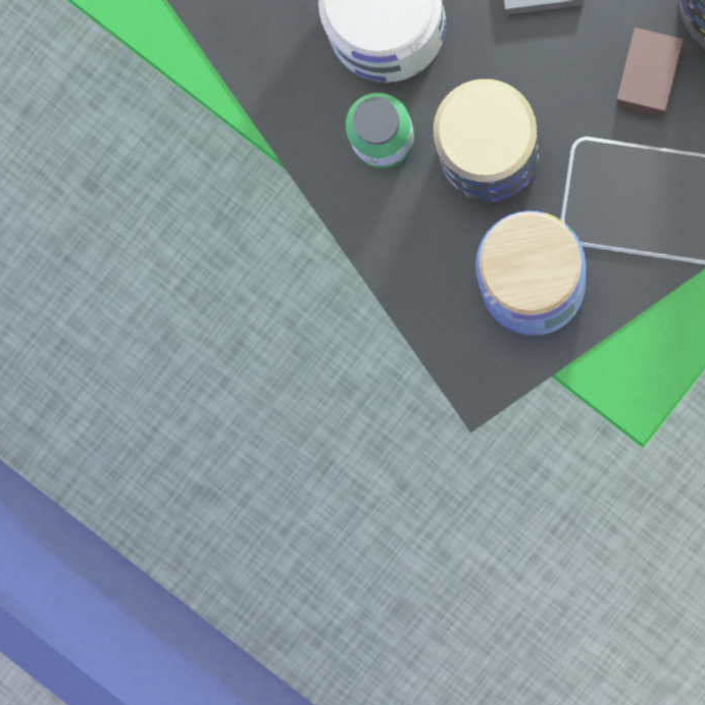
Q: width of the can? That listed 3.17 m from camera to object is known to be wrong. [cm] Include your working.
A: Distance ≈ 253.7 cm
Endpoints: (436, 147), (536, 133)
Size in the image = sqrt((536 - 436)^2 + (147 - 133)^2) = 101 px
Focal length ≈ 3970 px
Actual size = distance * size in the image / focal length = 253.7 * 101 / 3970 = 6.5 cm
